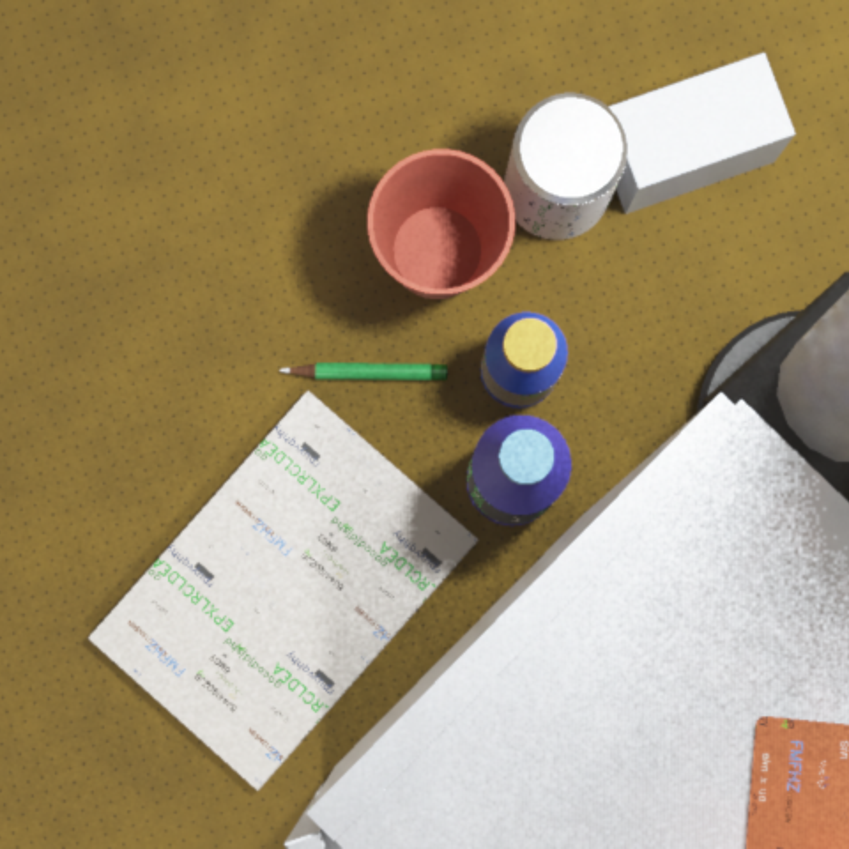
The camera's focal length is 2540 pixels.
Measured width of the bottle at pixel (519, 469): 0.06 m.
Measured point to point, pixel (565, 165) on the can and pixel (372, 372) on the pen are 0.21 m apart.
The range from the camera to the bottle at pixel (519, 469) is 1.53 m.
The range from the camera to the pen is 1.7 m.
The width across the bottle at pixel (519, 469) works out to 0.06 m.
